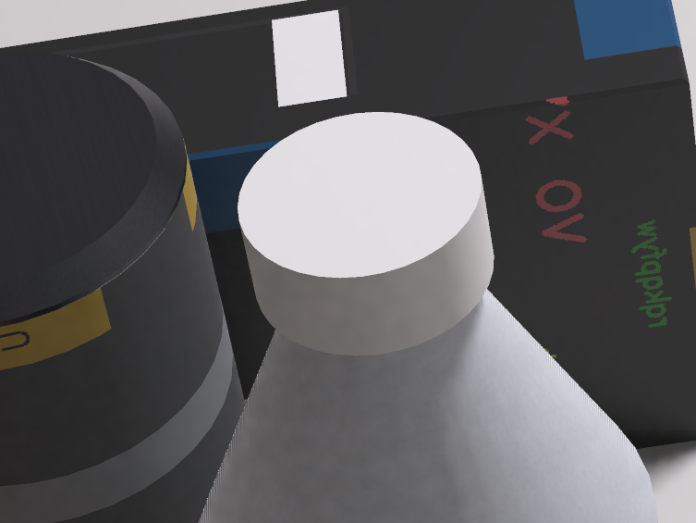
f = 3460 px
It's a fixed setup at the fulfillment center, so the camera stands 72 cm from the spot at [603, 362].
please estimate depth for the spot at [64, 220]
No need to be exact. About 61 cm
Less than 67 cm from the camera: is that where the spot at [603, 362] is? No
